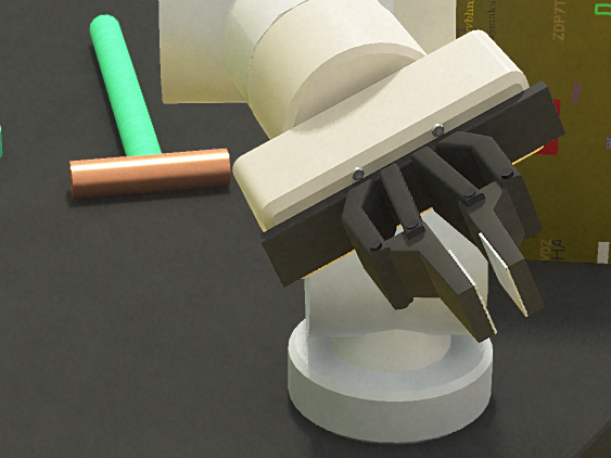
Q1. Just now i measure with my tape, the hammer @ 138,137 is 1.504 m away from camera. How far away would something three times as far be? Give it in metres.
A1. That comes to 4.512 m.

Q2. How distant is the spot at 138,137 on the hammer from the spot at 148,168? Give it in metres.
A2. In the real scene, the spot at 138,137 on the hammer and the spot at 148,168 are separated by 0.046 m, point to point.

